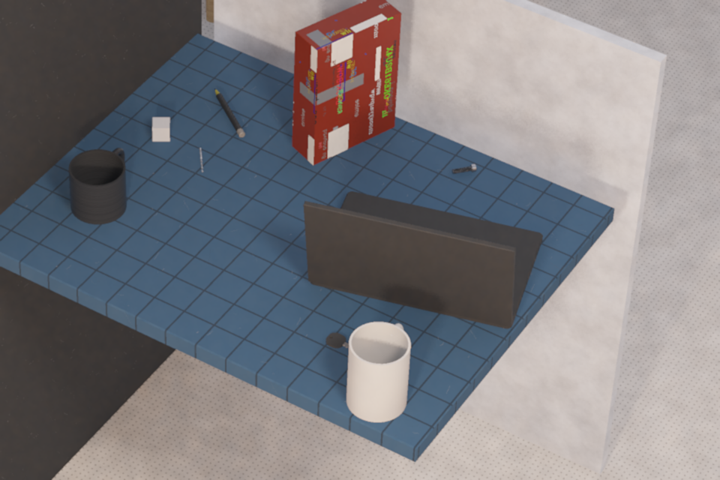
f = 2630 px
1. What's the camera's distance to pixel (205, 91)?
4.25 metres.
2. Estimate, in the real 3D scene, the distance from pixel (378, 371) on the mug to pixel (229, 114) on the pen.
0.7 metres.
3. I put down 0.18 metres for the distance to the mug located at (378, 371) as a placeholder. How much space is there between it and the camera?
3.66 metres.
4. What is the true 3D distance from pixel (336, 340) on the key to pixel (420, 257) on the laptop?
0.18 metres.
